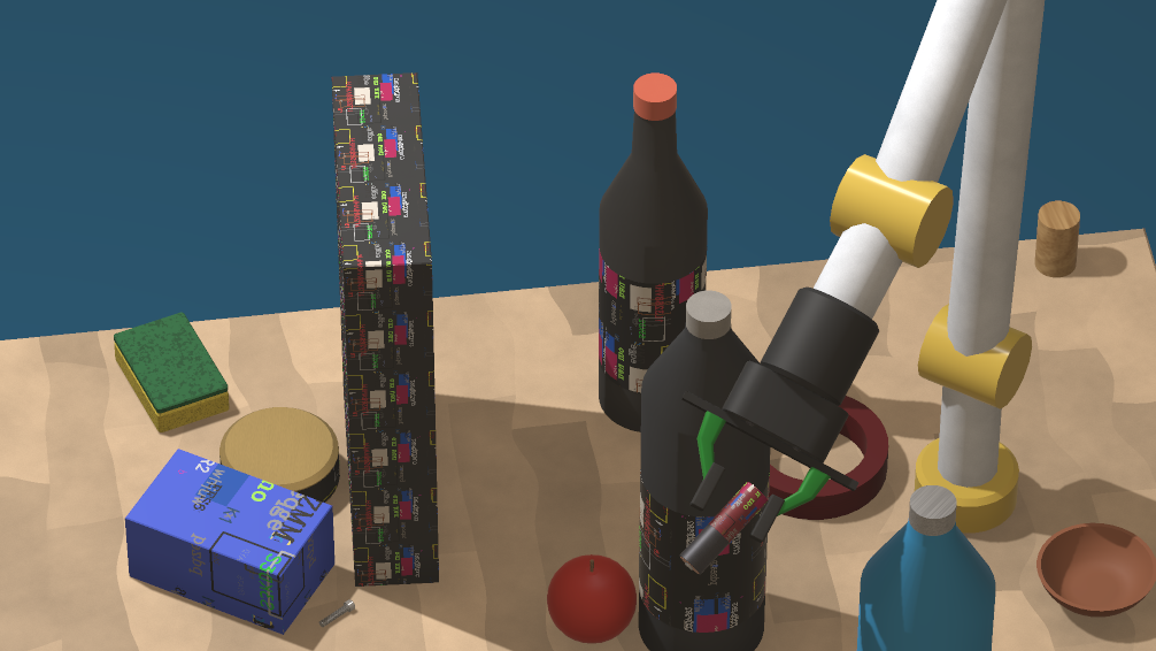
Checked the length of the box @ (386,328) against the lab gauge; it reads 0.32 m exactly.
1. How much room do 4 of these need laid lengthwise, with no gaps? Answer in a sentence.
Going by the figure you gave, it's 1.28 m.
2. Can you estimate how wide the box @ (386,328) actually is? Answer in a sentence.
The box @ (386,328) measures 0.05 m across.
